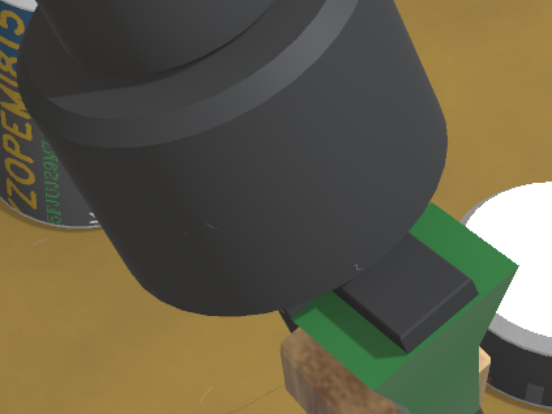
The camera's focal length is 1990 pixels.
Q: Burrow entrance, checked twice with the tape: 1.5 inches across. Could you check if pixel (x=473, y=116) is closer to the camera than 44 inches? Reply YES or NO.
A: YES
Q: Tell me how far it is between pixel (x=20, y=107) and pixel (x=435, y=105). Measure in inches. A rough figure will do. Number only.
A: 11
